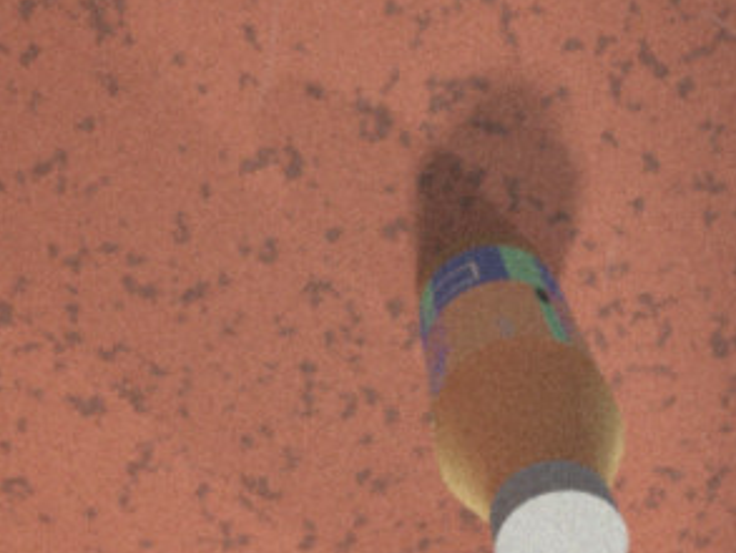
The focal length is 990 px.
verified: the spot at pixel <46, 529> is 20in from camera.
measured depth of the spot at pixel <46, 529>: 20in
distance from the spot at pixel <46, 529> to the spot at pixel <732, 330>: 14.2in
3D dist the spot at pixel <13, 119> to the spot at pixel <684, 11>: 11.4in
